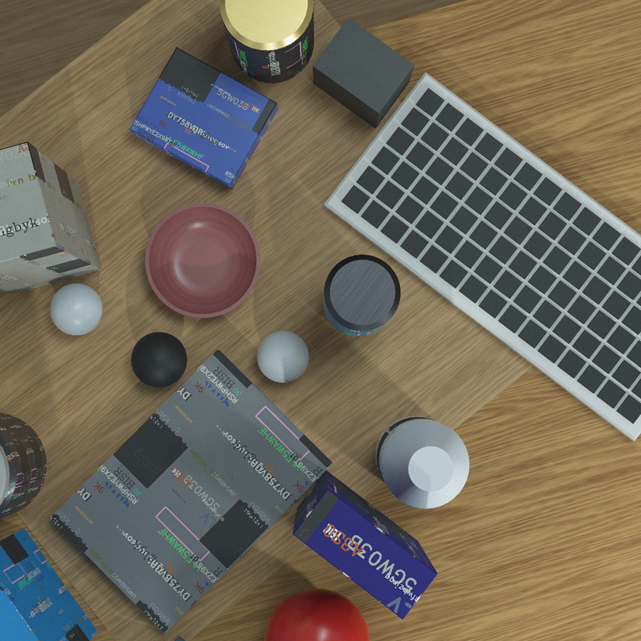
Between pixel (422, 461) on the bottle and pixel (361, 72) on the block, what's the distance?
29.9 centimetres
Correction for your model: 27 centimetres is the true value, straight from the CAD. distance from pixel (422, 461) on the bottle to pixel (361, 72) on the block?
27 centimetres
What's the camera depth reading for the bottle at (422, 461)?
86.4 centimetres
